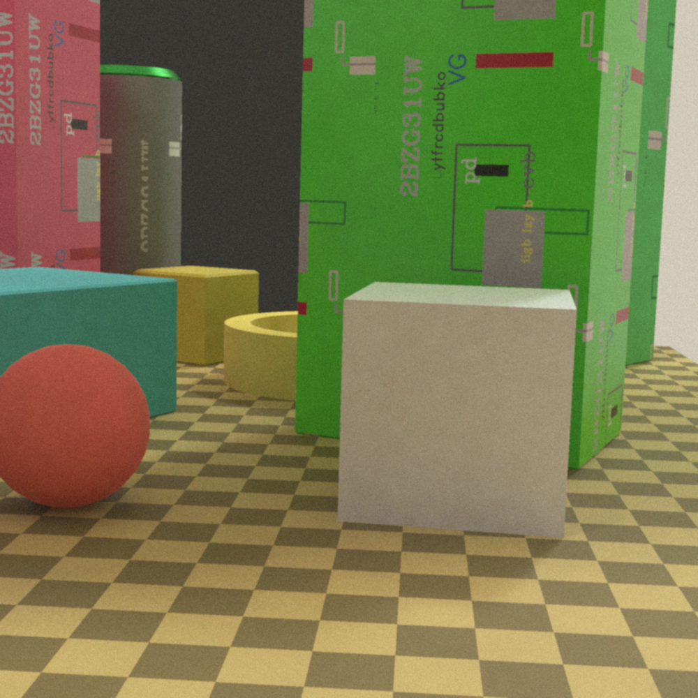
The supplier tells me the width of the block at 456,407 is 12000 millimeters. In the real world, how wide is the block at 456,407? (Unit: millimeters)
It looks closer to 54 millimeters, so I'd double-check that 12000 millimeters.
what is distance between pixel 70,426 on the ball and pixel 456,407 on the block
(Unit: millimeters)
around 89 millimeters
